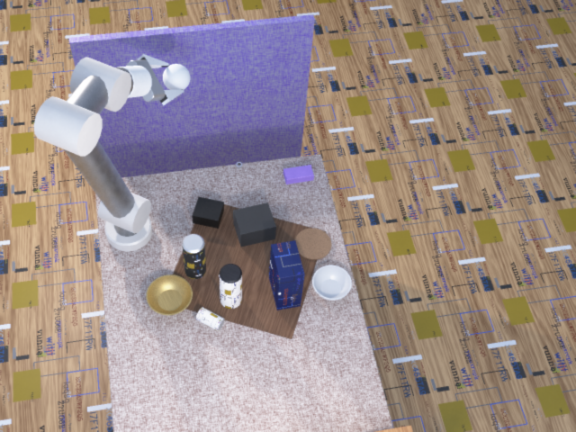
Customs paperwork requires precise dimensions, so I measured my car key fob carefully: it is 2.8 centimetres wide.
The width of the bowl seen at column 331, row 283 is 10 centimetres.
